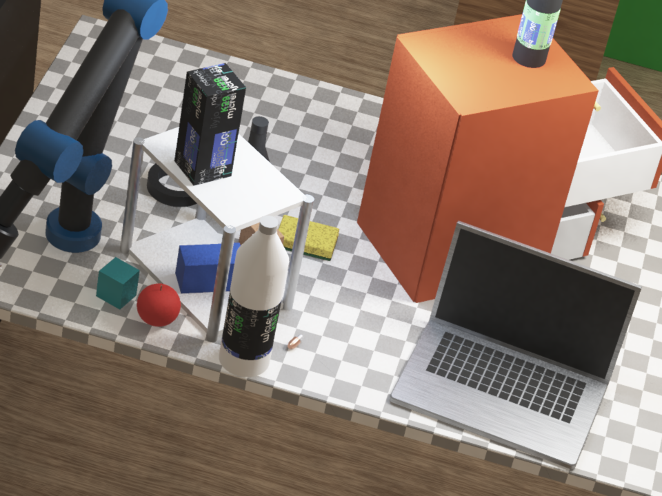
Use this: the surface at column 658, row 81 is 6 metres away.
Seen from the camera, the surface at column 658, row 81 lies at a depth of 6 metres.
